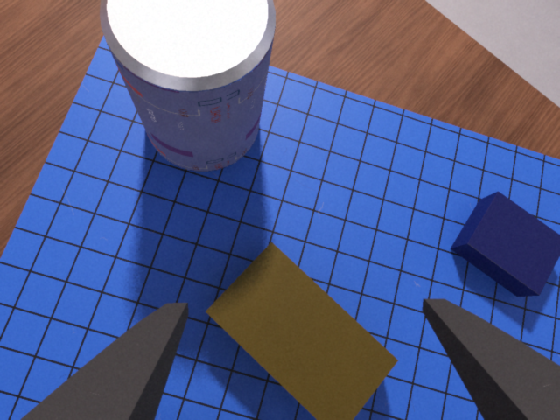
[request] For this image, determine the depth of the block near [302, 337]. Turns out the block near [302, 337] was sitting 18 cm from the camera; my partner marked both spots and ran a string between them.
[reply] 18 cm
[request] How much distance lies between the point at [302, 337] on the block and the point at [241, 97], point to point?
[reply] roughly 10 cm
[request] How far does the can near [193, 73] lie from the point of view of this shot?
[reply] roughly 13.5 cm
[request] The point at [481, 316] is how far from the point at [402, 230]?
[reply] roughly 5.8 cm
